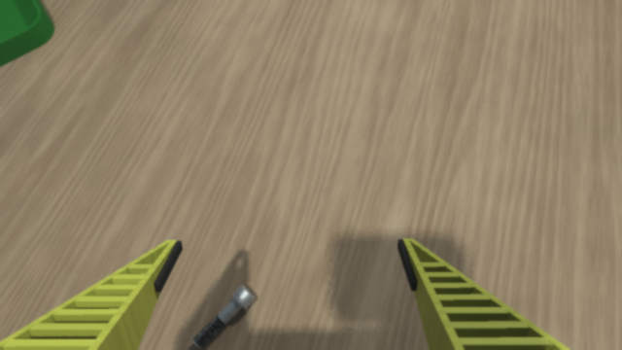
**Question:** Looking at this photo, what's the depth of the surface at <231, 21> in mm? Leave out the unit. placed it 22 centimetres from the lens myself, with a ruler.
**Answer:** 220

